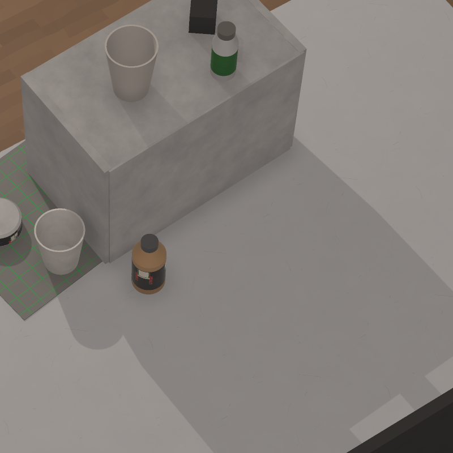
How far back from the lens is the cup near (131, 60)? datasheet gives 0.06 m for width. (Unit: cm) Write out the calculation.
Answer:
Physical span = 6.0 cm, as given
Endpoints: (109, 67), (155, 58)
Span in pixels = sqrt((155 - 109)^2 + (67 - 58)^2) = 47 px
Focal length: about 1810 px
Distance = focal length * physical span / span in pixels = 1810 * 6.0 / 47 = 231.1 cm
